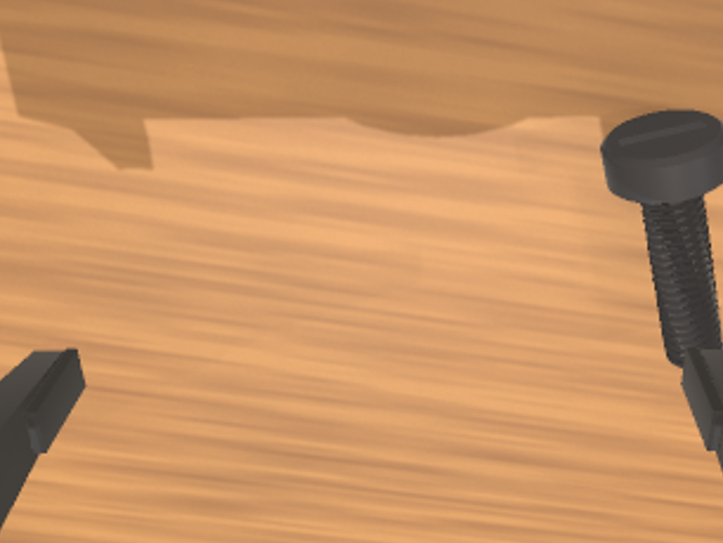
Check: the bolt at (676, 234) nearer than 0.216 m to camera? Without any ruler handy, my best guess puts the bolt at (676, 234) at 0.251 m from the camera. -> Yep.
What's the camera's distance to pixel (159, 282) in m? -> 0.186
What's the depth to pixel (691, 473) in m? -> 0.202
